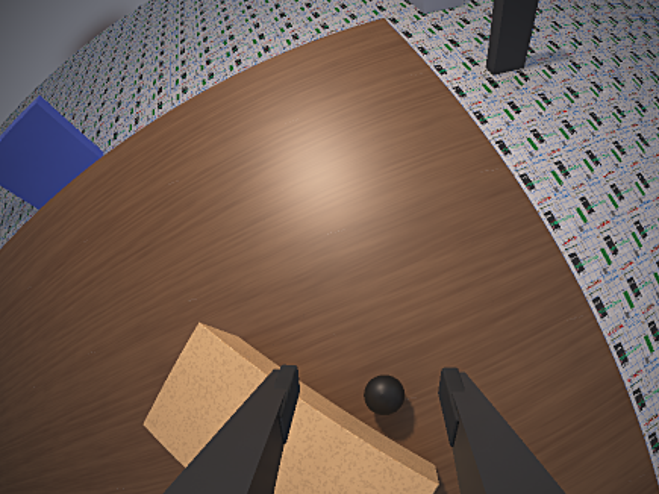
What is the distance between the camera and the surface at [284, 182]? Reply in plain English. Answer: The camera is 47.3 centimeters from the surface at [284, 182].
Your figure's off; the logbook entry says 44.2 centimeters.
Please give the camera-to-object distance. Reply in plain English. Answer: It's 44.2 centimeters.
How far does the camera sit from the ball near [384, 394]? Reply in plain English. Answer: 28.3 centimeters from the camera.
